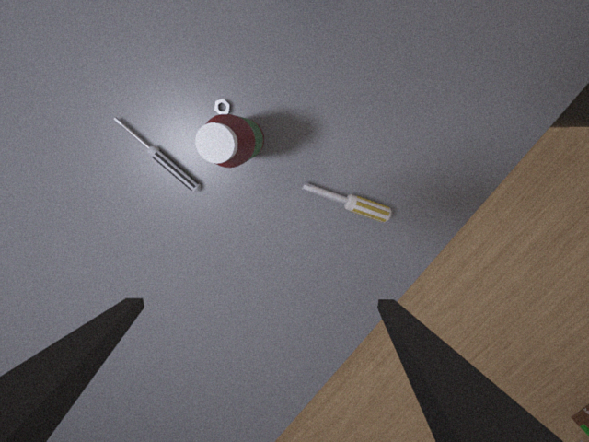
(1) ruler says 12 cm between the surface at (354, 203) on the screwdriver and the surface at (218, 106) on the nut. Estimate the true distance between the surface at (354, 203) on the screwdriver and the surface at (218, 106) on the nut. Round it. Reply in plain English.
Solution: The vector from the surface at (354, 203) on the screwdriver to the surface at (218, 106) on the nut has a length of 12 cm.
